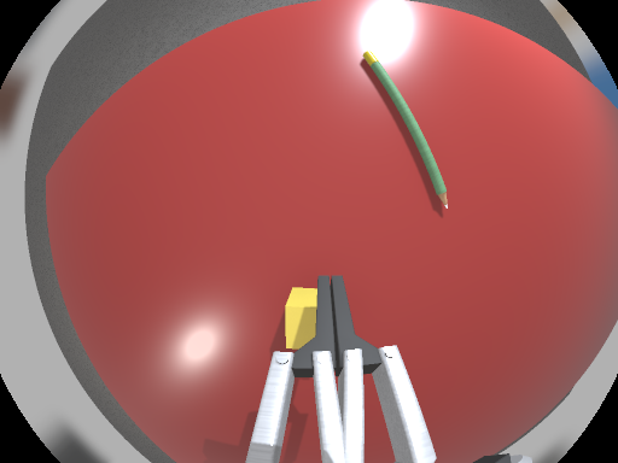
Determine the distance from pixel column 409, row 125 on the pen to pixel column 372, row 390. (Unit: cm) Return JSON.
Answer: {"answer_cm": 23.4}
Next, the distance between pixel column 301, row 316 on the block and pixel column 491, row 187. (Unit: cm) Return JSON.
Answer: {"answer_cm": 18.8}
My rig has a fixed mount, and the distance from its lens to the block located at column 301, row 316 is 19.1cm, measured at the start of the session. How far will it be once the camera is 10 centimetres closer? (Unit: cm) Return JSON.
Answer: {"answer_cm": 9.1}
